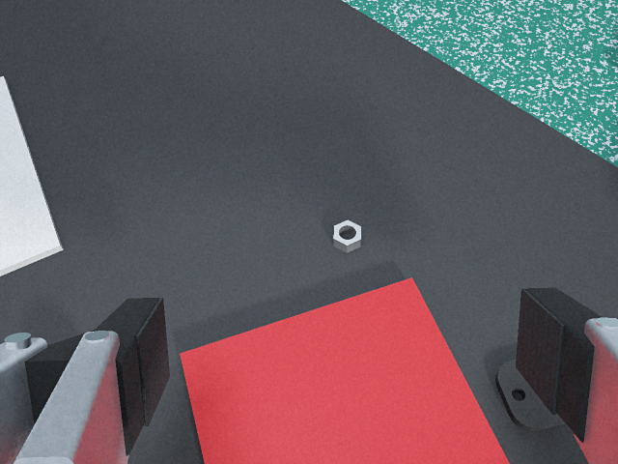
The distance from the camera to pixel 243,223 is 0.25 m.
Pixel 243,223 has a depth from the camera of 0.25 m.
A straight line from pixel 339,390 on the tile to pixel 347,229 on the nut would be 0.07 m long.
